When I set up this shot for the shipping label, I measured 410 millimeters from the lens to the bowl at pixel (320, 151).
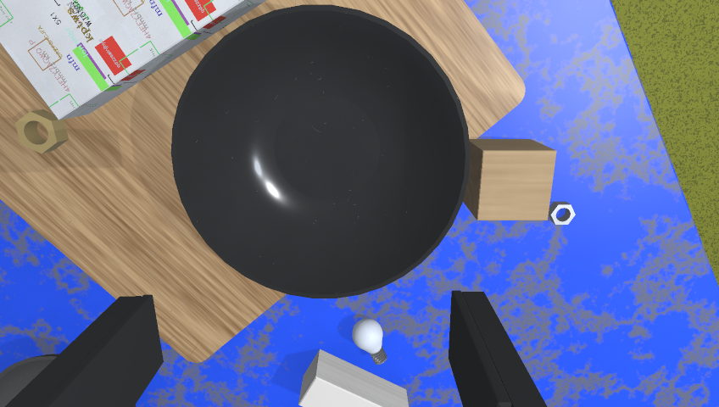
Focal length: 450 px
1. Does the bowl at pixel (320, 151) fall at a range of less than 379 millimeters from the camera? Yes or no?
No.
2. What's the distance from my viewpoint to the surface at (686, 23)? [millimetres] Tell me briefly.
It's 1466 millimeters away.
